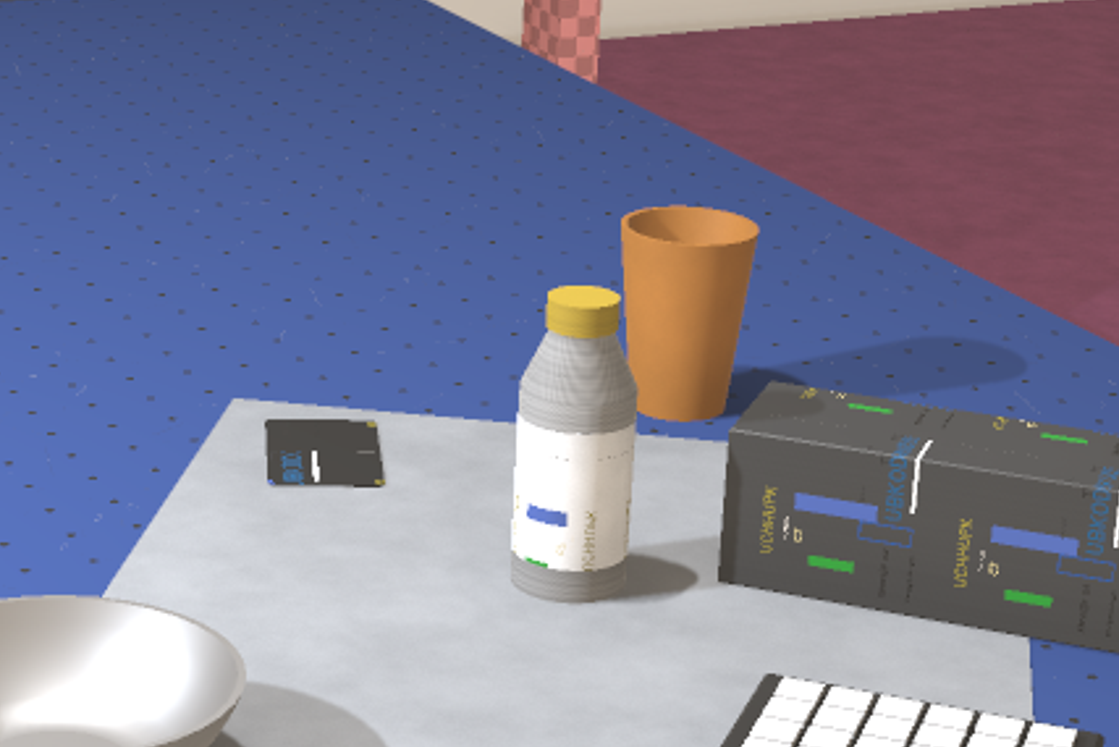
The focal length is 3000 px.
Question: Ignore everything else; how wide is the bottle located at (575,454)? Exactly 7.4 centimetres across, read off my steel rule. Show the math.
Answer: Real span ≈ 7.4 cm (from the question)
So the width is 7.4 cm.
